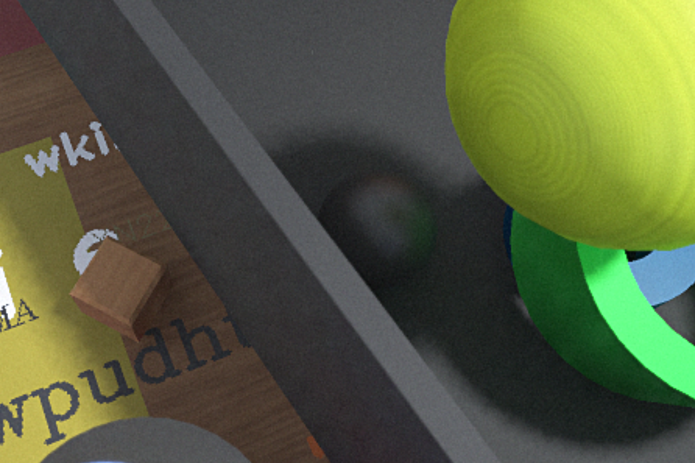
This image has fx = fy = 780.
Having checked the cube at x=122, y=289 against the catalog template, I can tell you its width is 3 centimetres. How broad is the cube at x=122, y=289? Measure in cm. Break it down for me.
Real size = 3.0 cm (your figure)
No estimate is needed, so the answer is 3.0 cm.
